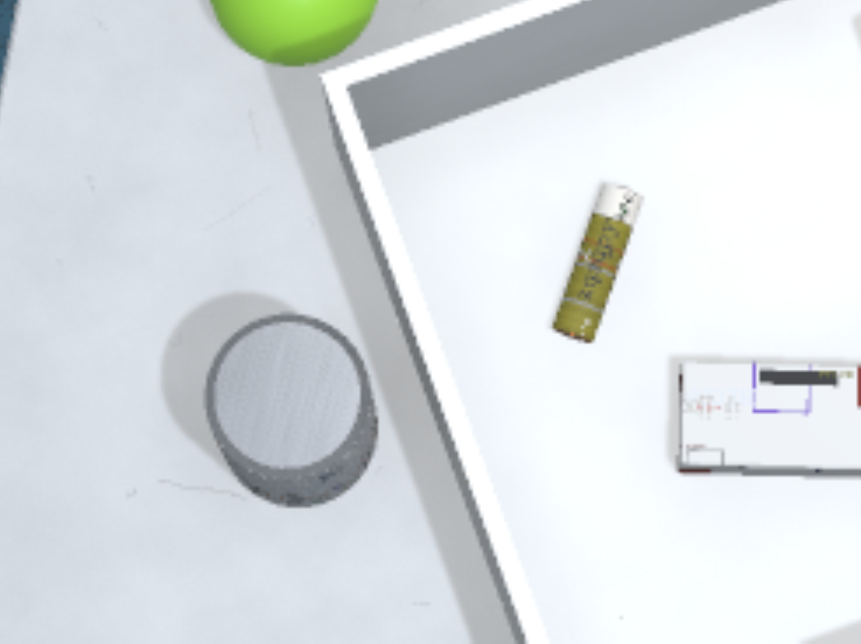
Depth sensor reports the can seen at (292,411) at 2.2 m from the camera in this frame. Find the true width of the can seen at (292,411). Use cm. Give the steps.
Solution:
Depth = 220.0 cm (given)
Endpoints: (208, 411), (372, 411)
Size in pixels = 372 - 208 = 164 px
Focal length ≈ 5480 px
True size = depth * size in pixels / focal length = 220.0 * 164 / 5480 = 6.6 cm
